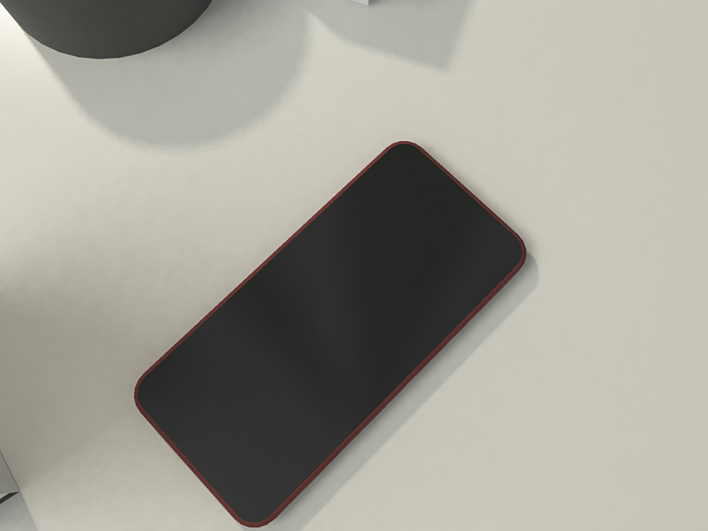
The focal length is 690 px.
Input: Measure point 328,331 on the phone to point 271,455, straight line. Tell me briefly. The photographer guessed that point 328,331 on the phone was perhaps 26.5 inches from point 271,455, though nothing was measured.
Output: 2 inches or so.
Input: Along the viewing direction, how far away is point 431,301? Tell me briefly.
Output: It's 10.7 inches away.
